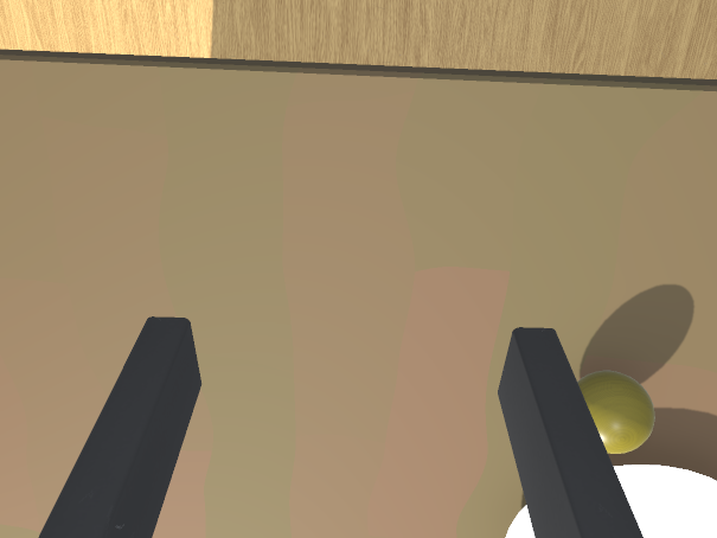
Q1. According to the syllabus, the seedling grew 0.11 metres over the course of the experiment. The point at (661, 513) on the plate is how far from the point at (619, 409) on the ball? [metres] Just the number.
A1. 0.112

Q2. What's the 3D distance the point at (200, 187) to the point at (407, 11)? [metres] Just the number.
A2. 0.895

